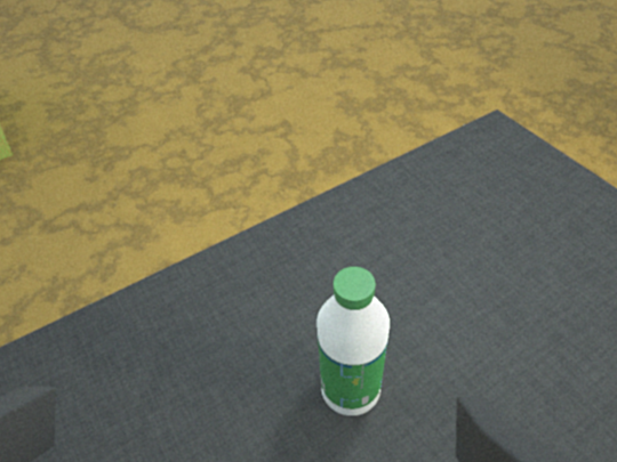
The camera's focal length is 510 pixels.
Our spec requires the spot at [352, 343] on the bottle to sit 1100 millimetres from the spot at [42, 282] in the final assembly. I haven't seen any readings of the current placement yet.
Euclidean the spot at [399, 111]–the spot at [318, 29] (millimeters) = 718
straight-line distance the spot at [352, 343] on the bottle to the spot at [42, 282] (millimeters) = 1348
